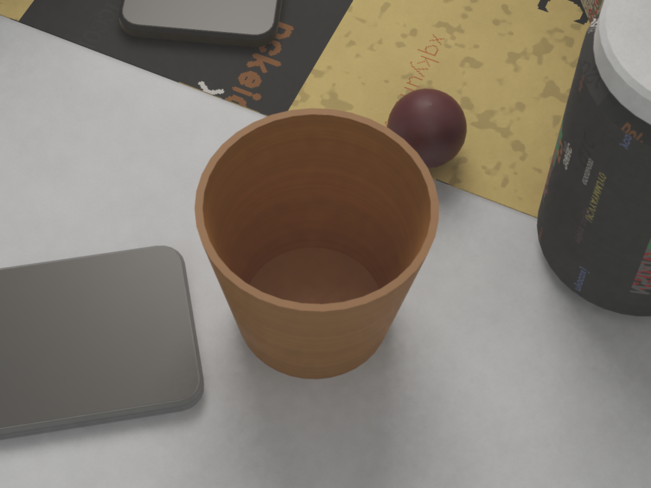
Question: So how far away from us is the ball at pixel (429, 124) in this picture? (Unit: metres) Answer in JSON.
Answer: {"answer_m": 0.622}

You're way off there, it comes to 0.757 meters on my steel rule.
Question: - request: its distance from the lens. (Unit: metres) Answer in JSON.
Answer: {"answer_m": 0.757}

